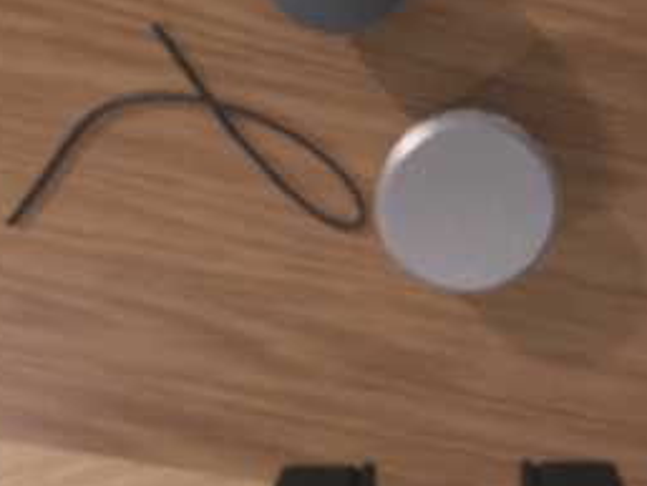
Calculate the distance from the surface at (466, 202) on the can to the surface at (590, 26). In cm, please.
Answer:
10.1 centimetres
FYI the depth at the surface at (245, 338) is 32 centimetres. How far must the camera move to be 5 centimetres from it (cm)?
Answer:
27 centimetres
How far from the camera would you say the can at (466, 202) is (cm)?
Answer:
23.4 centimetres
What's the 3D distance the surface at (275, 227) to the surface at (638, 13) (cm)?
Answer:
20.4 centimetres
